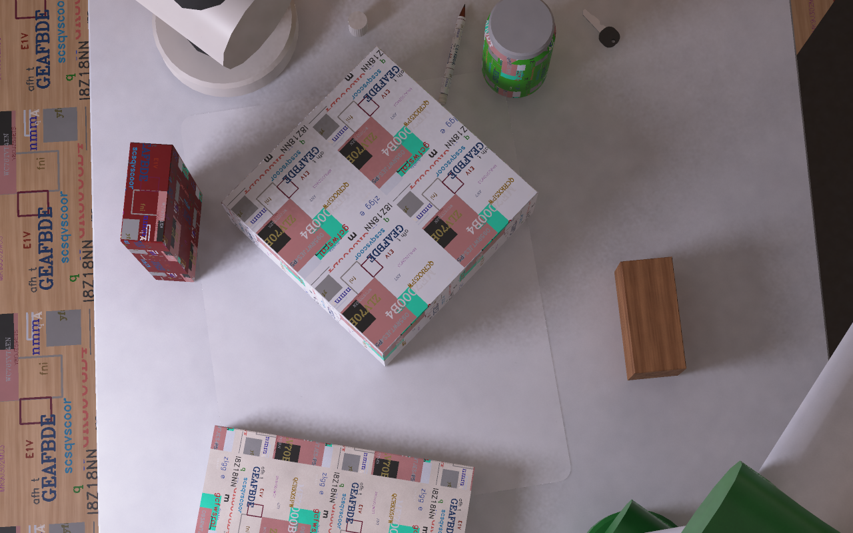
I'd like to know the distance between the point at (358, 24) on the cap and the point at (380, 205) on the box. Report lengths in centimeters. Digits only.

21

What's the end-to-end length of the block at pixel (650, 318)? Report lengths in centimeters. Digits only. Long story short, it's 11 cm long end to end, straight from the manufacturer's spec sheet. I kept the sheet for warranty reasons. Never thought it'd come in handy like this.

11

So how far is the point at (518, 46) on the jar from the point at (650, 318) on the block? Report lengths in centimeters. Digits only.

28

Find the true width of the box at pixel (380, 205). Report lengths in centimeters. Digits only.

21

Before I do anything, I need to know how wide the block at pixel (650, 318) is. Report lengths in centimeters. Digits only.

5

